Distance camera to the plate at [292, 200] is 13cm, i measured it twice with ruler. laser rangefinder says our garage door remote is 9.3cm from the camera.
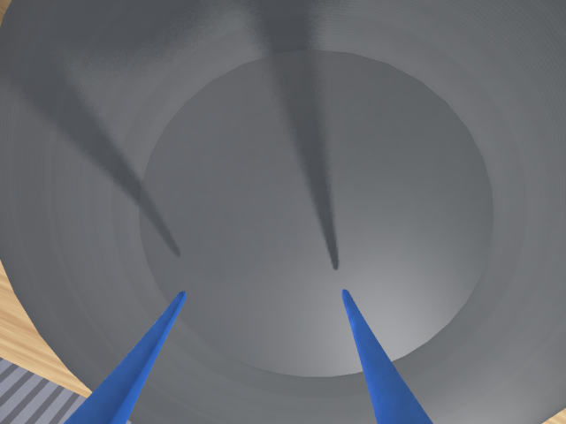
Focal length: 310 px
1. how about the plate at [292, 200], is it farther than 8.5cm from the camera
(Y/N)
Y
